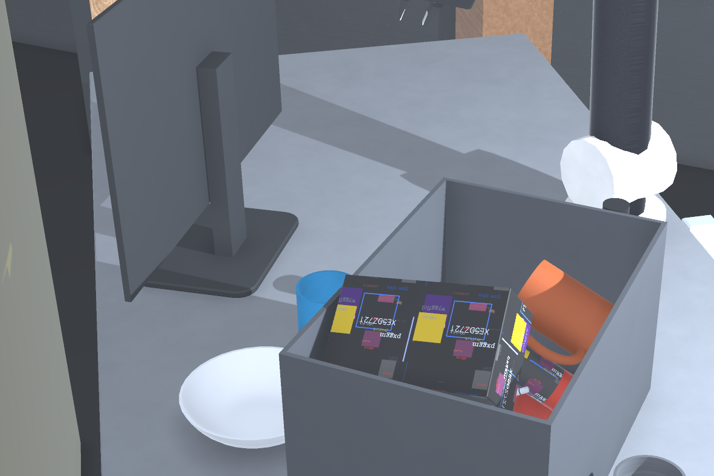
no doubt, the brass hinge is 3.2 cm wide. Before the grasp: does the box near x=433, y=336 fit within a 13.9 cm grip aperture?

yes

